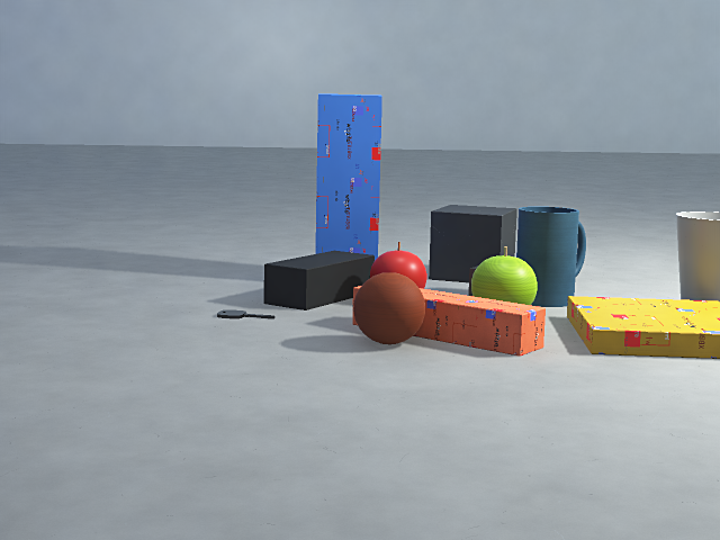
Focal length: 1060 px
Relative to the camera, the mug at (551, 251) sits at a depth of 46 inches.
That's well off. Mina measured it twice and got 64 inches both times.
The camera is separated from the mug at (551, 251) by 64 inches.
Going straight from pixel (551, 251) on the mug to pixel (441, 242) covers 10 inches.
